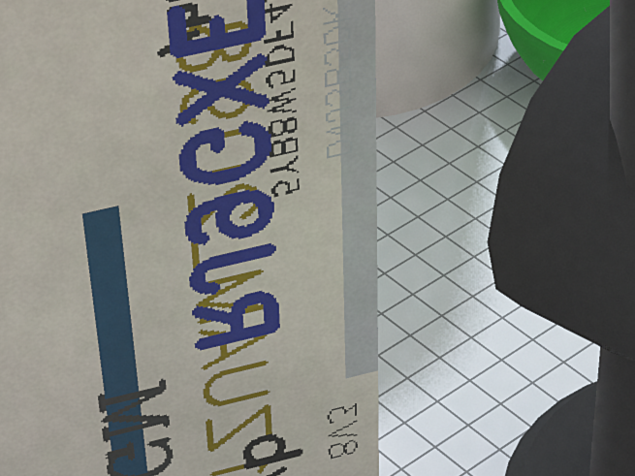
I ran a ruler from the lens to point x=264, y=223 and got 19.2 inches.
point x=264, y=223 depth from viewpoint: 19.2 inches
